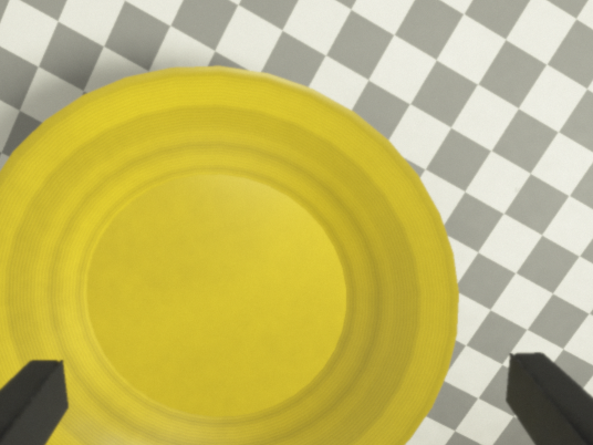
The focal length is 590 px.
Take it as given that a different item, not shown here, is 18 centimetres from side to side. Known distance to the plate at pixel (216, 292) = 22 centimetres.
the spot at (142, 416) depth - 22.9 centimetres
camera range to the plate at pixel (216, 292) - 22 centimetres
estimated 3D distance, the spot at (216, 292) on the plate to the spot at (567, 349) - 13.8 centimetres
